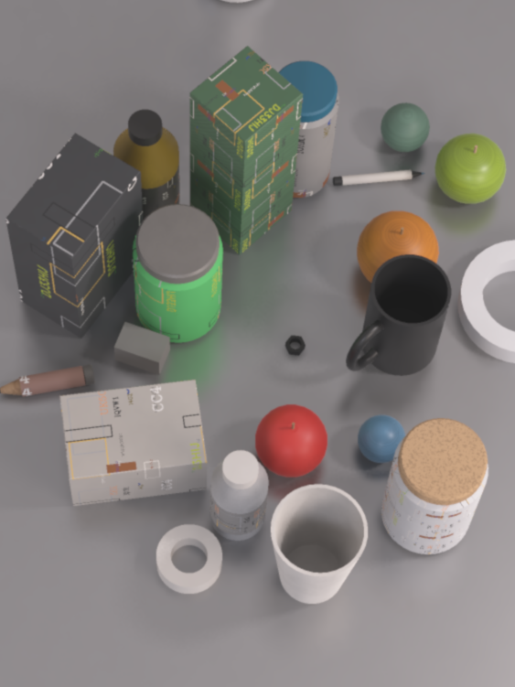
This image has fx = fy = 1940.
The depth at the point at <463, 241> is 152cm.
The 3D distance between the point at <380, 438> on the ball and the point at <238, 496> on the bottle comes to 13cm.
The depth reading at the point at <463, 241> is 152cm.
